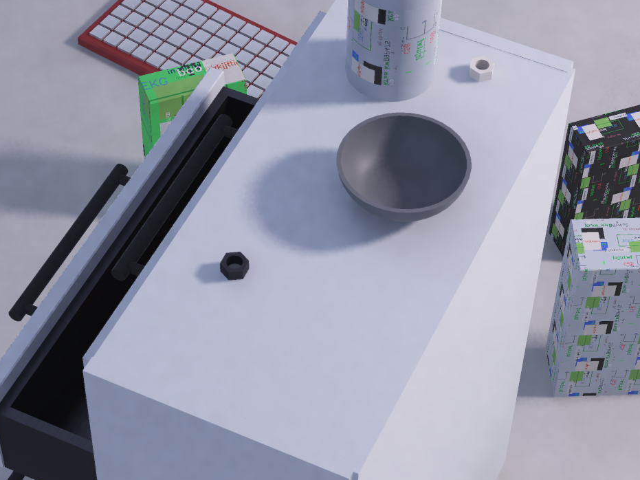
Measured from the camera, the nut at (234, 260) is 117.8 cm away.
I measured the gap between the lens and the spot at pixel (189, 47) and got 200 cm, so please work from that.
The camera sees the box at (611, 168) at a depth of 174.8 cm.
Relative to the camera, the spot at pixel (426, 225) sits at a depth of 120.6 cm.
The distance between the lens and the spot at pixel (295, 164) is 123.8 cm.
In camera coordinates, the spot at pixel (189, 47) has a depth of 200 cm.
